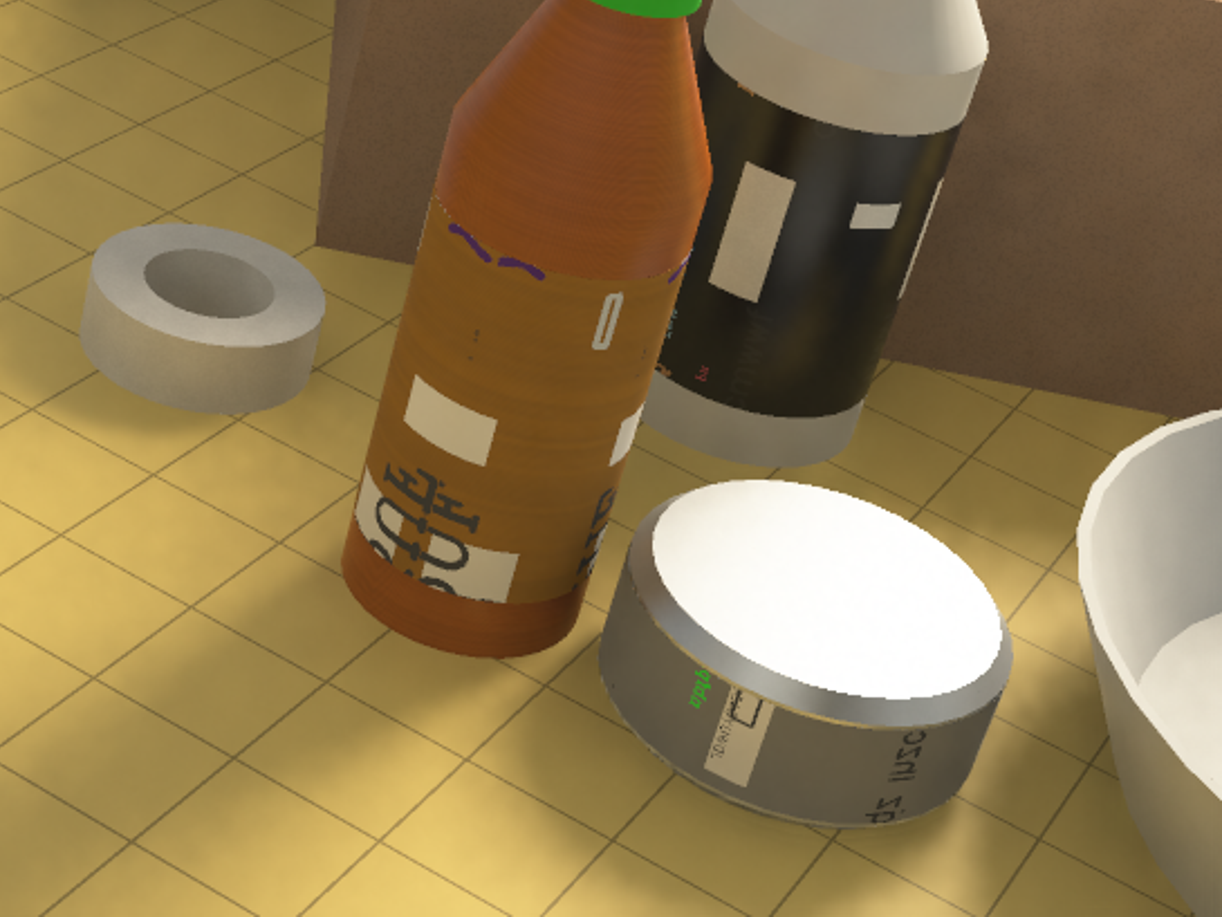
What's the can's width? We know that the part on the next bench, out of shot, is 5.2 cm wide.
8.3 cm
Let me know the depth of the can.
57.7 cm
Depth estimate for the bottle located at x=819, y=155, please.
66.2 cm
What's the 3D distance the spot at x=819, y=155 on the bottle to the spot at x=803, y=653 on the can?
13.8 cm
